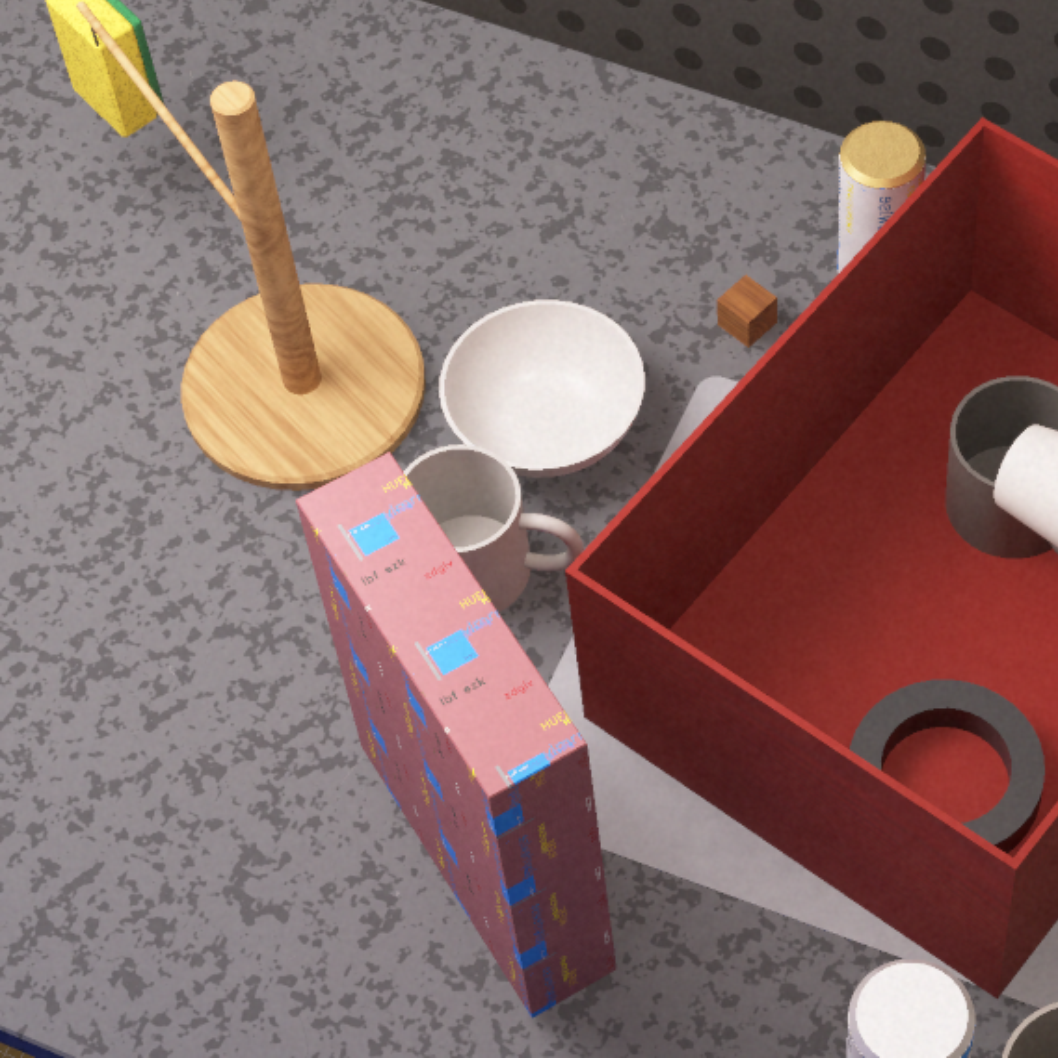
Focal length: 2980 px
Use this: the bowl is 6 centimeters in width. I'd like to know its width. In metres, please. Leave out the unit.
0.06
